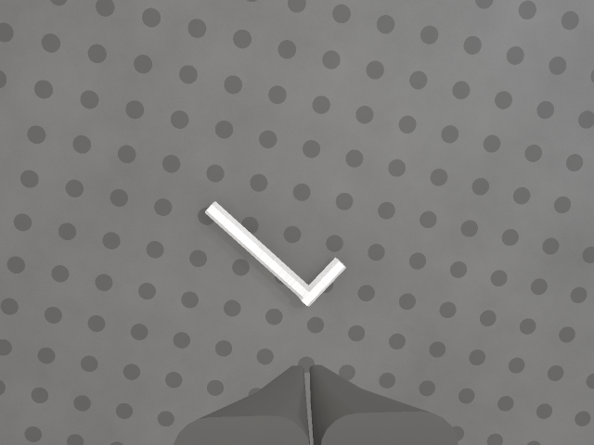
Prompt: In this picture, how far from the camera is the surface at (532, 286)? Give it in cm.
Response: approx. 33.7 cm

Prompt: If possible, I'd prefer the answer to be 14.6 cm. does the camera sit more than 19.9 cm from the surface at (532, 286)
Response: yep

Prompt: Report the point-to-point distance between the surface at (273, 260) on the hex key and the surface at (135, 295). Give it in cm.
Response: approx. 8.6 cm

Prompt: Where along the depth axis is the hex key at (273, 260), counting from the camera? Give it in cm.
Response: approx. 32 cm

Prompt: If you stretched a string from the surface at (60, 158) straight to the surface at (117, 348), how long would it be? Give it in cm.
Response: approx. 11.8 cm

